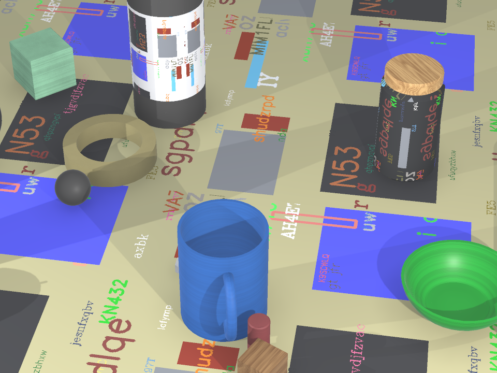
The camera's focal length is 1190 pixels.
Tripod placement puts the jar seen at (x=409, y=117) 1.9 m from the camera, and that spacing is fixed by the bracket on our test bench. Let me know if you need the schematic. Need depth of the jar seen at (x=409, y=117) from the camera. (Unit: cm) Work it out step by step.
Distance from the camera = 190.0 cm (as stated)
There's nothing to calculate: the depth is 190.0 cm.
